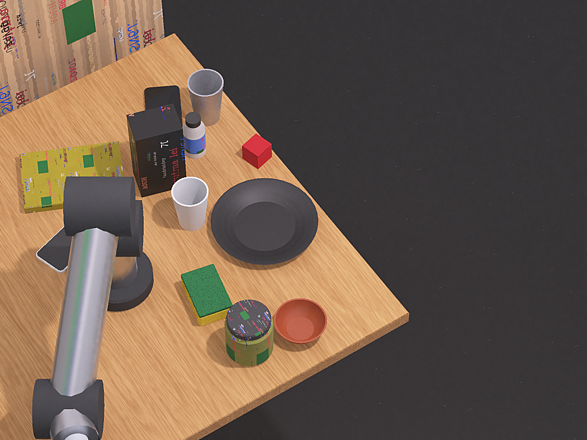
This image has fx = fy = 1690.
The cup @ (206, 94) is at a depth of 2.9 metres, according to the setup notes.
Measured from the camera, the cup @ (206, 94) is 2.9 metres away.
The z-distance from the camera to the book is 2.85 metres.
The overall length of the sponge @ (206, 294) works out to 0.09 metres.
